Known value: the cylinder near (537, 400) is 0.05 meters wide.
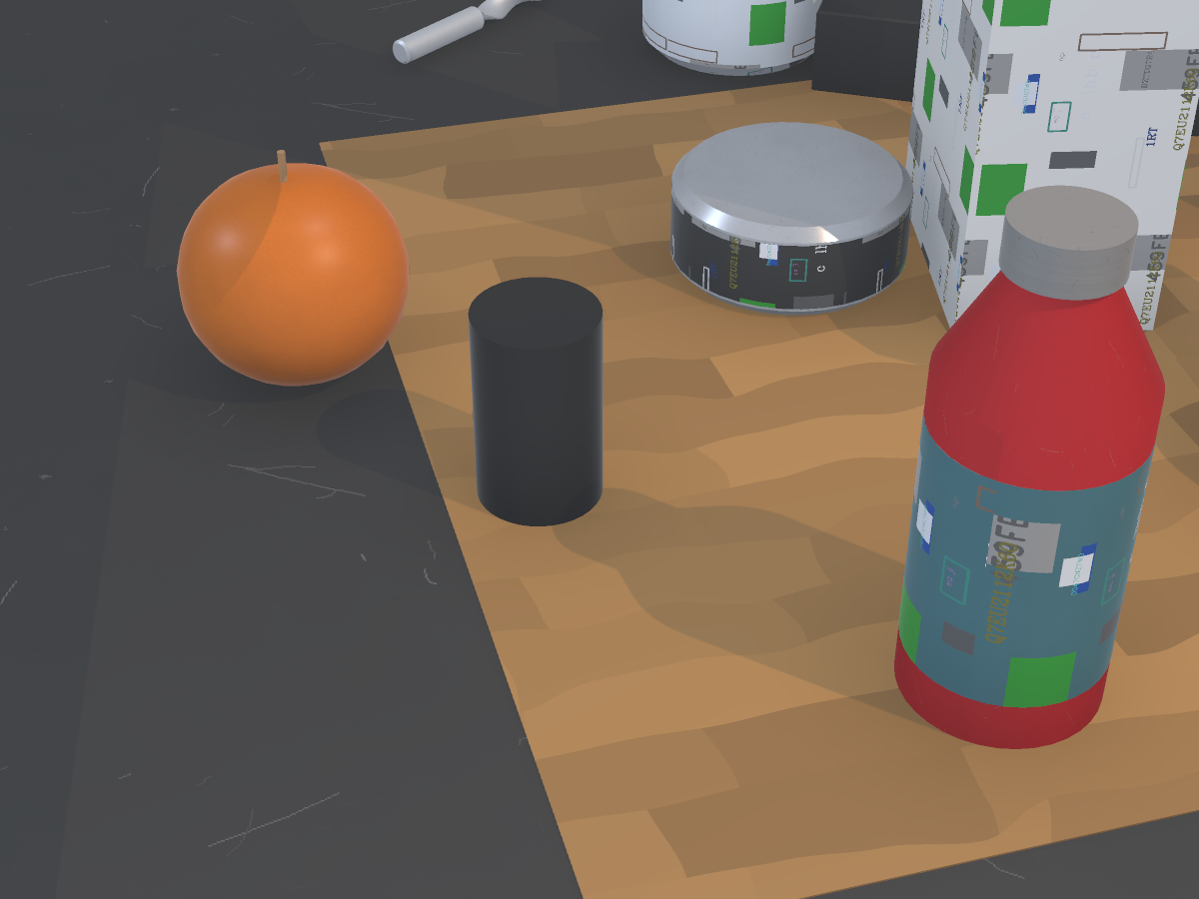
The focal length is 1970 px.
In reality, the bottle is 0.07 meters wide.
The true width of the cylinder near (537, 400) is 0.05 meters.
